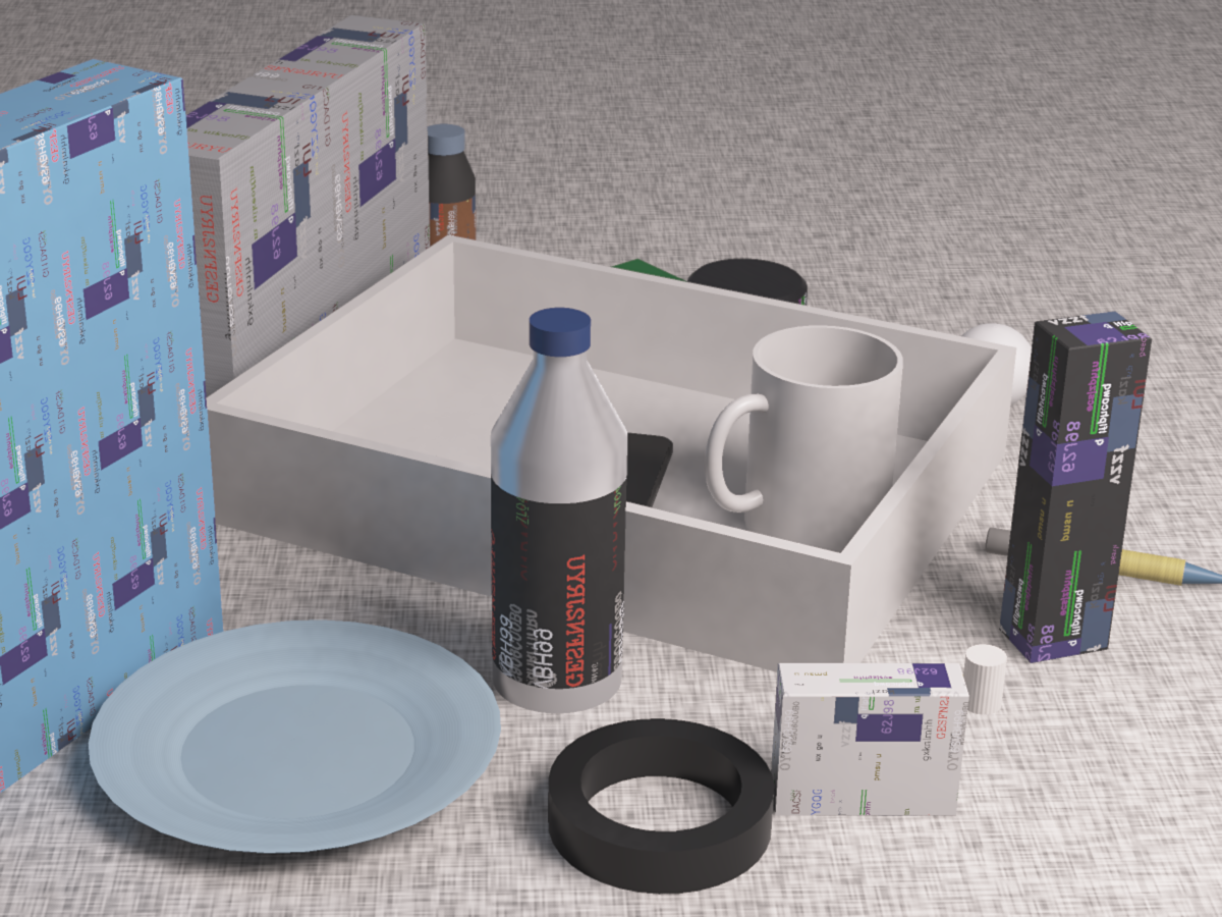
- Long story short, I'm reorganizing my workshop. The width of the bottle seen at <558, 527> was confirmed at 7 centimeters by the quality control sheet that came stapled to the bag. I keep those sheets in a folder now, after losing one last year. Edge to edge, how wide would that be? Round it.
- 7 centimeters
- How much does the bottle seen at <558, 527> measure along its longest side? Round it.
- About 22 centimeters
